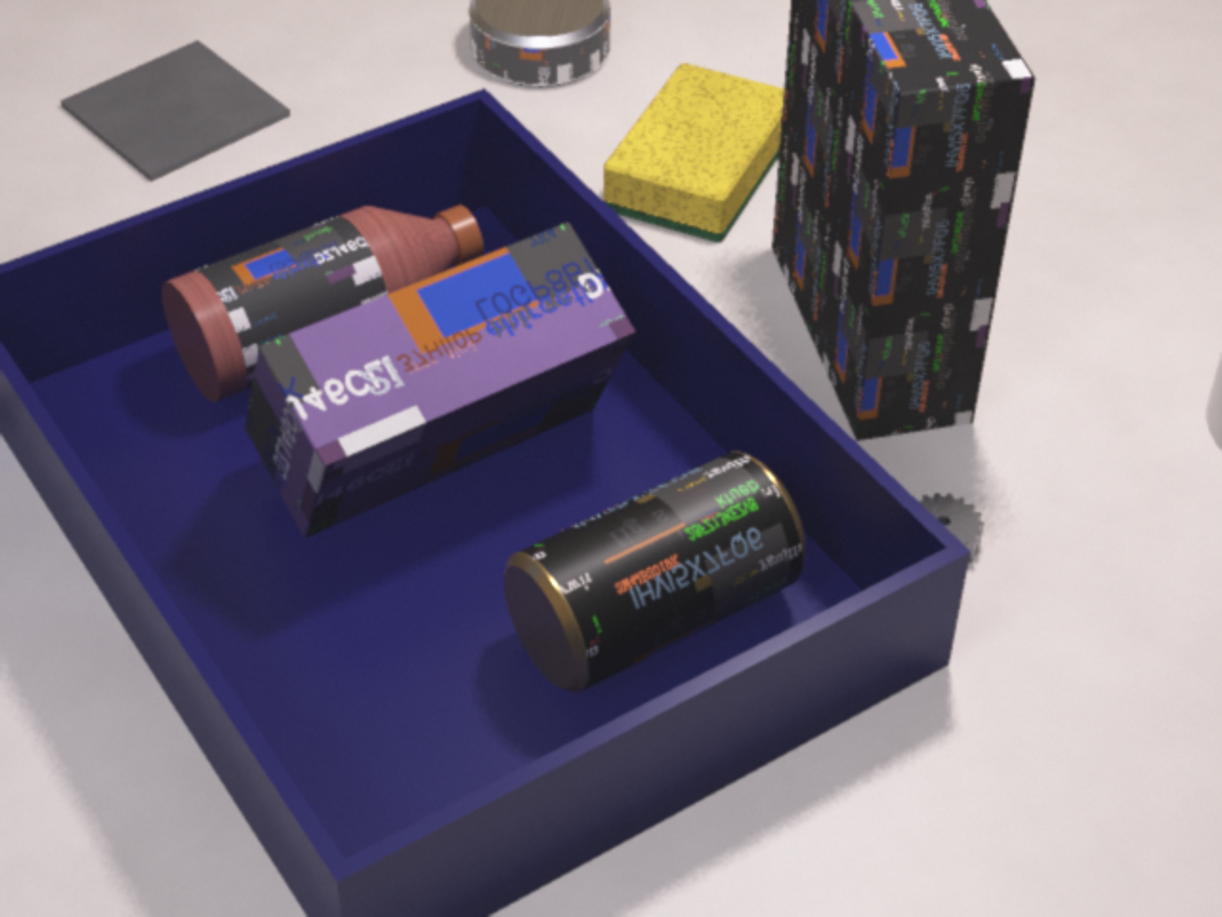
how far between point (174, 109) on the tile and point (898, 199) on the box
489 mm

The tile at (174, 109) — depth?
1206 mm

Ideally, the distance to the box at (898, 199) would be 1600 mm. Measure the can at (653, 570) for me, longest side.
133 mm

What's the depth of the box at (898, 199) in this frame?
914 mm

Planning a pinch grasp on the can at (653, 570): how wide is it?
64 mm

